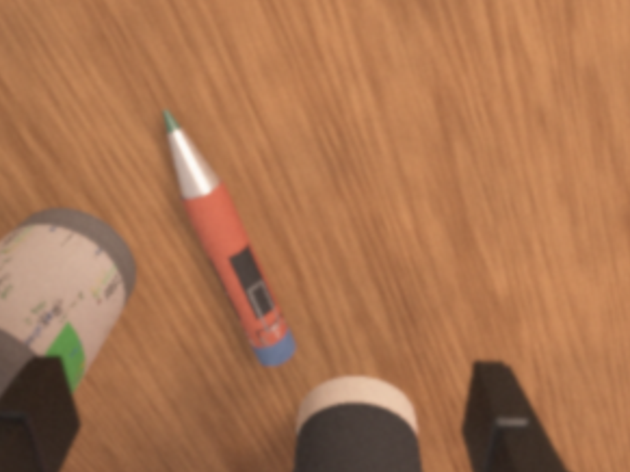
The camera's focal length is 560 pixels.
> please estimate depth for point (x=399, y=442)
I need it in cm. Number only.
22.9
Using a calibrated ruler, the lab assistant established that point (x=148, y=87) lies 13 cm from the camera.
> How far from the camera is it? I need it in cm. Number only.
13
